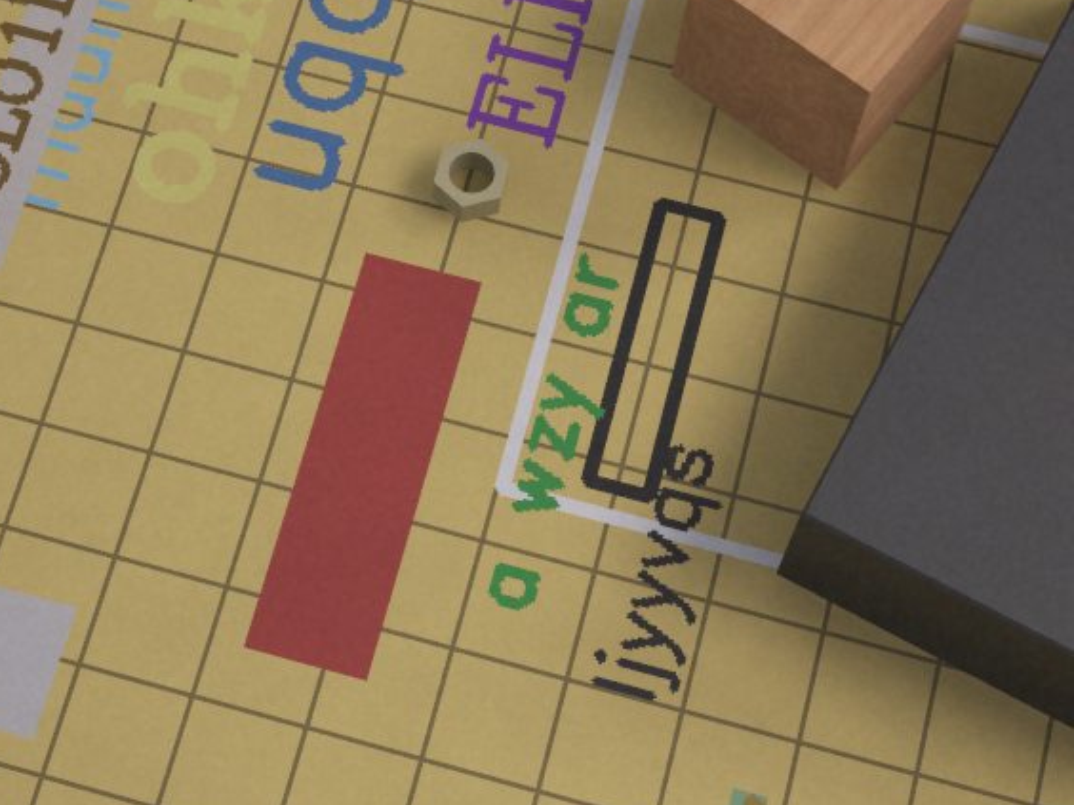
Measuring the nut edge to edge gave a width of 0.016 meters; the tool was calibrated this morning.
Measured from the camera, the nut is 0.692 meters away.
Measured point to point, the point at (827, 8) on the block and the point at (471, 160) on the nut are 0.091 meters apart.
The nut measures 0.016 meters across.
